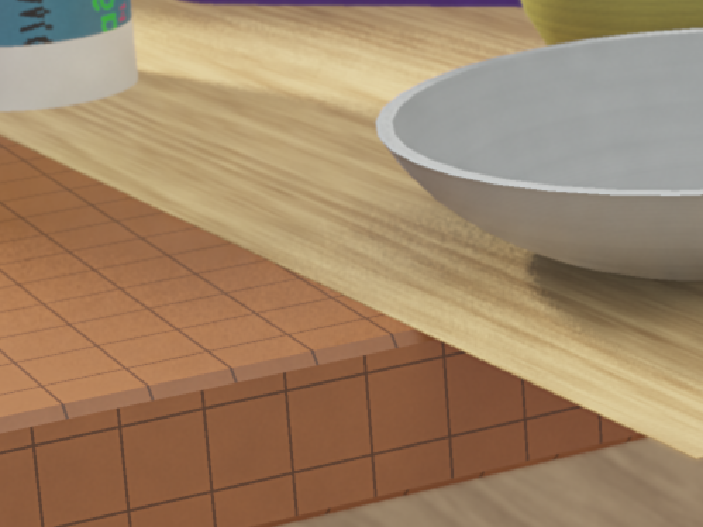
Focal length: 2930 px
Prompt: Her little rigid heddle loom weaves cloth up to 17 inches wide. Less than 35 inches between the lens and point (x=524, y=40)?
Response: yes

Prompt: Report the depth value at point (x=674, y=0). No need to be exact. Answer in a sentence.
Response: Its depth is about 24 inches.

